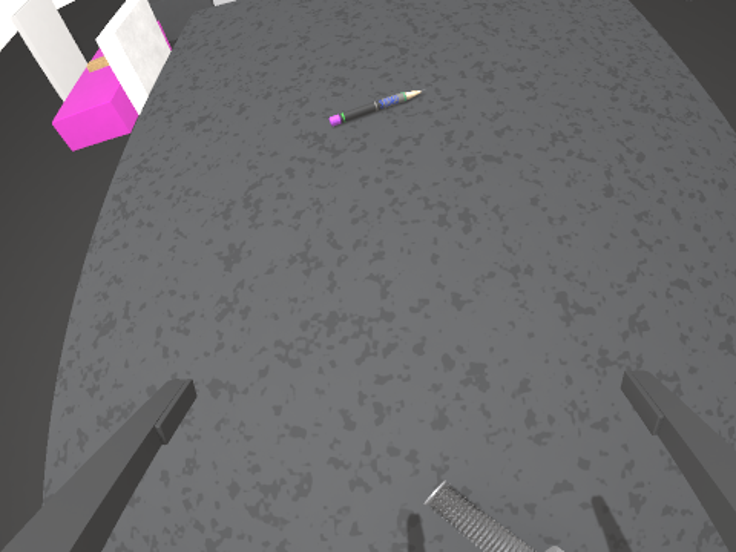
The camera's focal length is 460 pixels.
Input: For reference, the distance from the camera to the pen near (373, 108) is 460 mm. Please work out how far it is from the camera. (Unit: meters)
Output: 0.46
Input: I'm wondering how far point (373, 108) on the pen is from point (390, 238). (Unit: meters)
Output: 0.166
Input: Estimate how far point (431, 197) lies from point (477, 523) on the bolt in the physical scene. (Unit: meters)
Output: 0.27
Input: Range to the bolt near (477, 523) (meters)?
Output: 0.239
